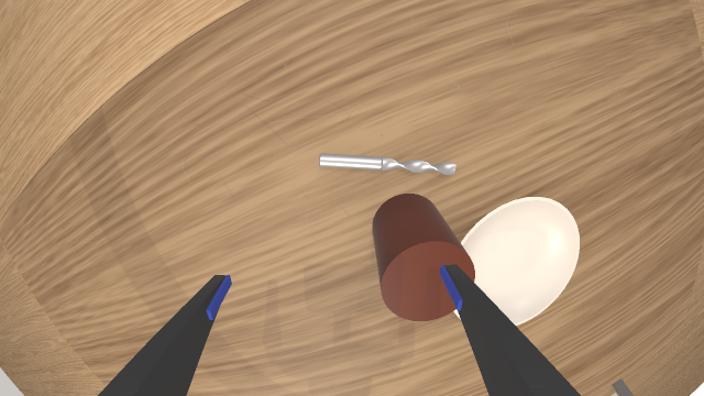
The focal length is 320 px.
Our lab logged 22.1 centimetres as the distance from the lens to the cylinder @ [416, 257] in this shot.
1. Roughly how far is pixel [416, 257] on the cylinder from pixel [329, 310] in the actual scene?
Around 18.7 centimetres
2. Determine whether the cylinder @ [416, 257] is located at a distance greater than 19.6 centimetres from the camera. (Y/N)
Y
